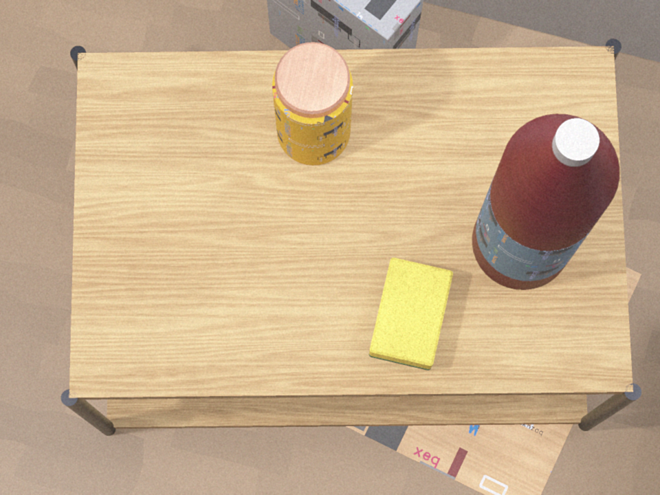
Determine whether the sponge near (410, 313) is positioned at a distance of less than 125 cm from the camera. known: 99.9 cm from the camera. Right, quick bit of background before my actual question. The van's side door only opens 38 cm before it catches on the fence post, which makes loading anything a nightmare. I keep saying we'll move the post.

Yes

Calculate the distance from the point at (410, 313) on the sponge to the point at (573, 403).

Approximately 24.5 cm

